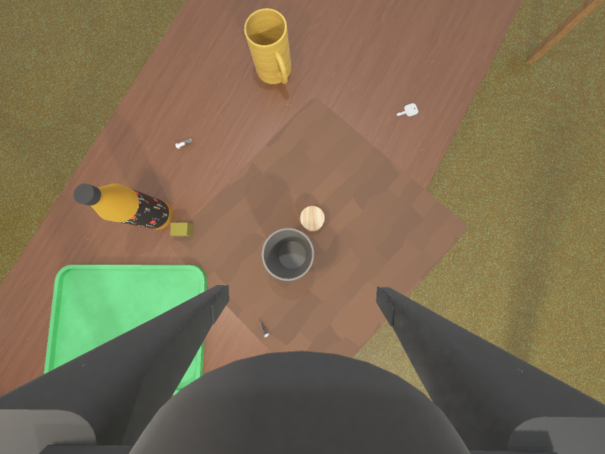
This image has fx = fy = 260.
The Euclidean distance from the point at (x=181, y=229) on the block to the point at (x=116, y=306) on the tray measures 209 millimetres.
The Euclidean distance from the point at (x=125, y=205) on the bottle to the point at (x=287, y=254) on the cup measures 290 millimetres.
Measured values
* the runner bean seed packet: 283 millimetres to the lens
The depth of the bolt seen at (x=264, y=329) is 504 millimetres.
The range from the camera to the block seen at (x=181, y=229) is 518 millimetres.
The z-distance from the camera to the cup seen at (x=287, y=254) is 524 millimetres.
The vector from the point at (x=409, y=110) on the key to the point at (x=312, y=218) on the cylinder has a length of 313 millimetres.
